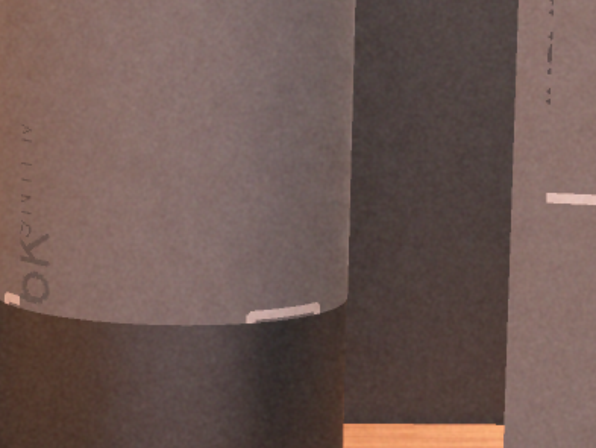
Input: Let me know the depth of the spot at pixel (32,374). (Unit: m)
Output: 0.788 m
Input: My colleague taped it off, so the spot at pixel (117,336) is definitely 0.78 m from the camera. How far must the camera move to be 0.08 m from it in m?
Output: 0.7 m
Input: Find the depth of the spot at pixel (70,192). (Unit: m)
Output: 0.78 m
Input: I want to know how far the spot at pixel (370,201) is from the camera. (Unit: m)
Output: 0.872 m
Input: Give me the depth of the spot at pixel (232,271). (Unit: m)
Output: 0.779 m
